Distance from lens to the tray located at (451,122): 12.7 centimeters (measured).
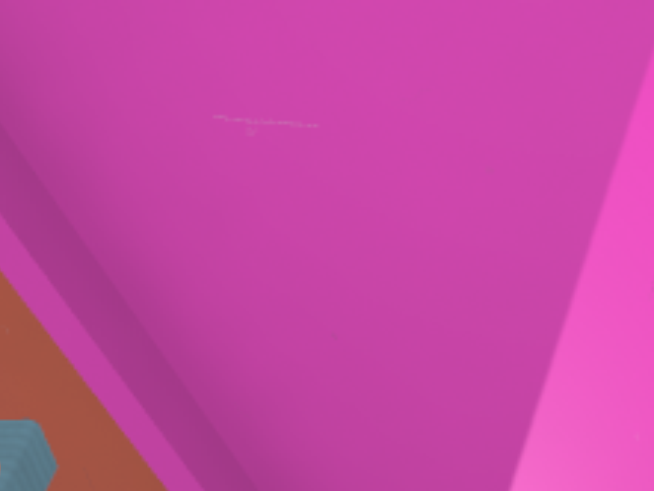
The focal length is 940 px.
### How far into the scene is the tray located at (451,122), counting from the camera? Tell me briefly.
The stated value is 12.7 centimeters.

